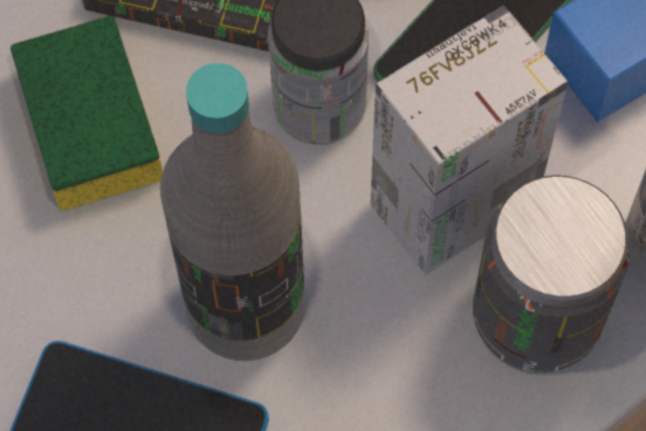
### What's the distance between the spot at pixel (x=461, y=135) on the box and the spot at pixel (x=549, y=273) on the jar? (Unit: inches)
3.7 in.

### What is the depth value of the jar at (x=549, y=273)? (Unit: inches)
39.7 in.

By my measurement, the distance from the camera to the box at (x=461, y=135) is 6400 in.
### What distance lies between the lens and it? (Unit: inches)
6400 in can't be right. It looks like about 39.2 in.

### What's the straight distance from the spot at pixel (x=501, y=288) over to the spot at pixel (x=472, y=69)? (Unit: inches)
5 in.

